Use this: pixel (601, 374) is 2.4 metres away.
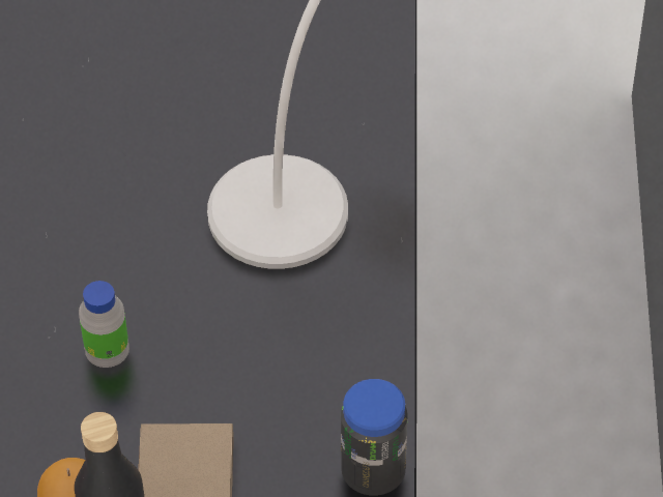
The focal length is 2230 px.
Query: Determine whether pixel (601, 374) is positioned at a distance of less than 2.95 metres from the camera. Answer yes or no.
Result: Yes.
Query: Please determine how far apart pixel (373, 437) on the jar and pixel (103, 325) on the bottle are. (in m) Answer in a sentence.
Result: Between pixel (373, 437) on the jar and pixel (103, 325) on the bottle, the distance is 0.23 metres.
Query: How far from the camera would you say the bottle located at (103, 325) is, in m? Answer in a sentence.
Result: Relative to the camera, the bottle located at (103, 325) sits at a depth of 1.64 metres.
